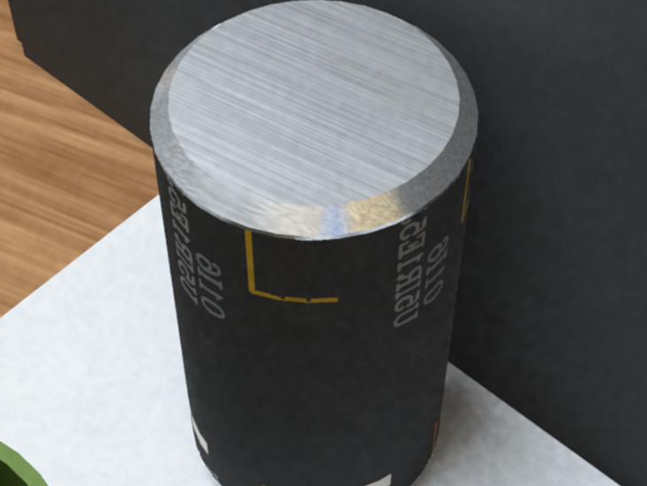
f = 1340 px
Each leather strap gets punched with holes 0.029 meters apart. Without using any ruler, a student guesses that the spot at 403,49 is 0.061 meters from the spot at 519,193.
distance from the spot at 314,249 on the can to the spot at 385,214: 0.015 meters
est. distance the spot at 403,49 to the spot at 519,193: 0.05 meters
